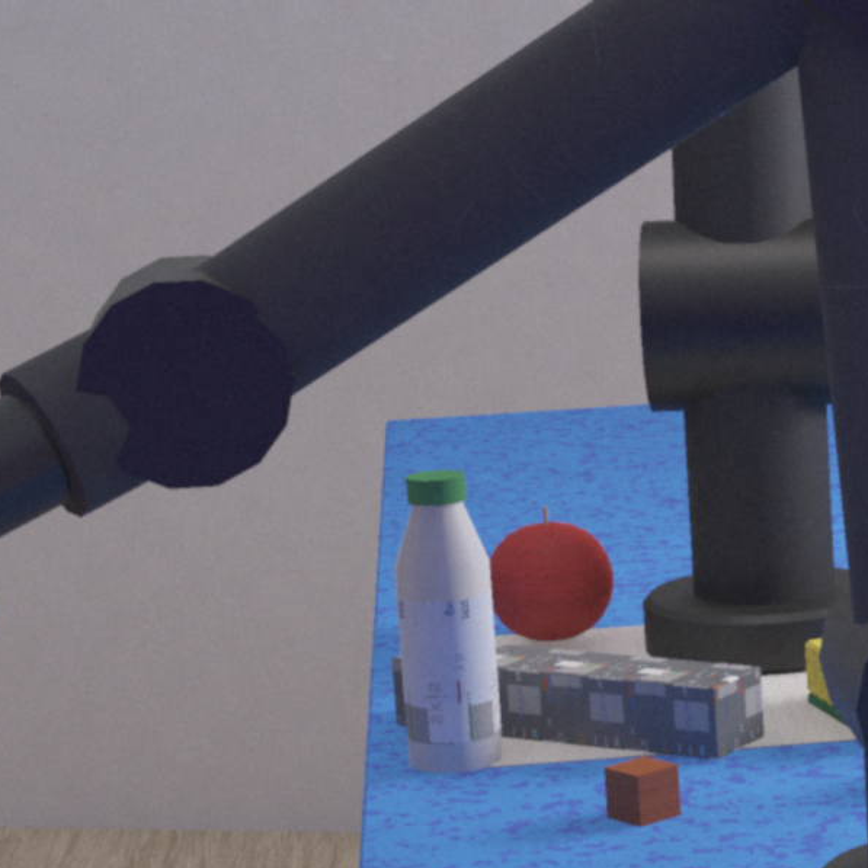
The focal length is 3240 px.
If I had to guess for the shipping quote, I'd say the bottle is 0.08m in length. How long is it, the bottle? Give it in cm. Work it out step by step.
Depth: about 164.2 cm
Opposite edges: (434, 470), (456, 771)
Size in the image = sqrt((456 - 434)^2 + (771 - 470)^2) = 302 px
Actual size = depth * size in the image / focal length = 164.2 * 302 / 3240 = 15.3 cm
